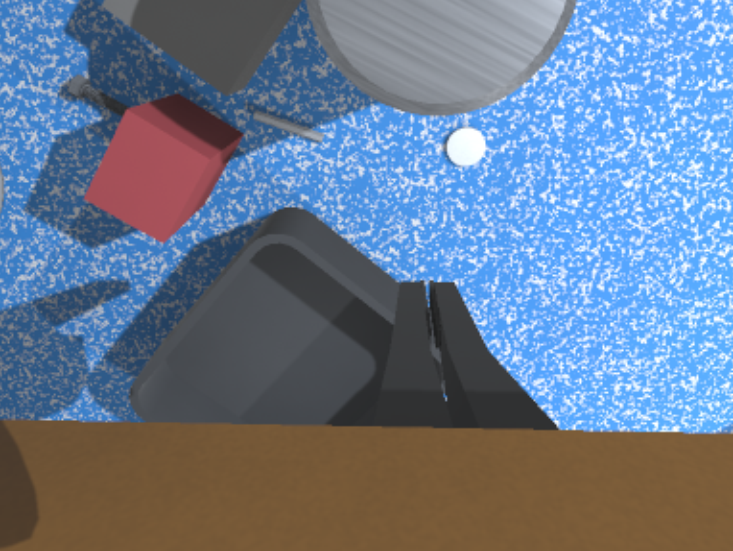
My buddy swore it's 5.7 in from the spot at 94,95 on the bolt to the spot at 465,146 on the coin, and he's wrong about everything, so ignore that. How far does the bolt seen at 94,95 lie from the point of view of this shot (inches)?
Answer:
10
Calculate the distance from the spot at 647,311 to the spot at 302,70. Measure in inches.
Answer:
8.6
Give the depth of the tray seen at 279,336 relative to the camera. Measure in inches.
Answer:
12.2
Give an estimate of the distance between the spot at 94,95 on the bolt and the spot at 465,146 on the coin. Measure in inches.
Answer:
6.8
